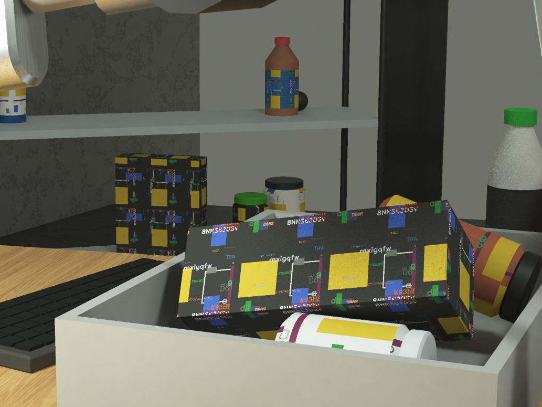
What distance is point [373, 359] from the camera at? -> 31.4 inches
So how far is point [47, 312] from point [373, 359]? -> 15.4 inches
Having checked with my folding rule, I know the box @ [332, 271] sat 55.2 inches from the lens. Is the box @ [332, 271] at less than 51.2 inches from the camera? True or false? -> false
